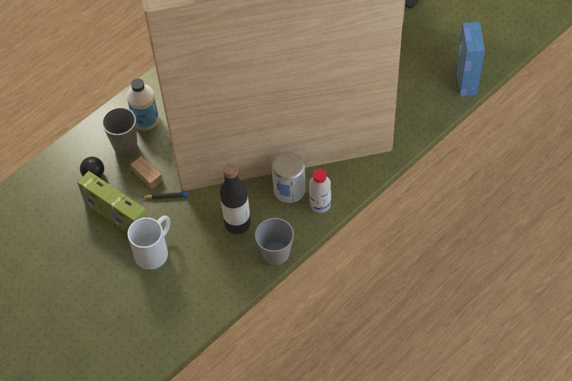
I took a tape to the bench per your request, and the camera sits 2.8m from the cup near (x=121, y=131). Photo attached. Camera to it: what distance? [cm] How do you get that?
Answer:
Distance = 280.0 cm (given)
So the depth is 280.0 cm.
